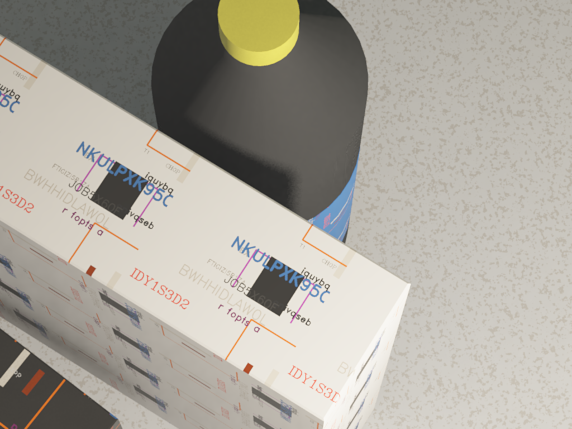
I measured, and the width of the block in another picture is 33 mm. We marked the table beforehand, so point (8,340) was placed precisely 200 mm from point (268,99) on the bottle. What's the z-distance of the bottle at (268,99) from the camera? 662 mm.
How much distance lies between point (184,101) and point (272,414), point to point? 105 mm.
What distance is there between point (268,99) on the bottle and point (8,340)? 200 mm.
